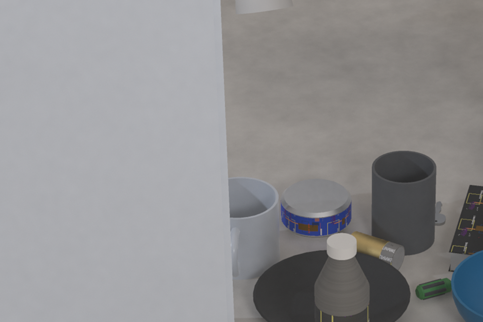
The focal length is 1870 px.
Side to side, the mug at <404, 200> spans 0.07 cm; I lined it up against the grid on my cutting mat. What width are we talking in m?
That 0.07 cm doesn't fit this picture. I'd estimate 0.07 m.
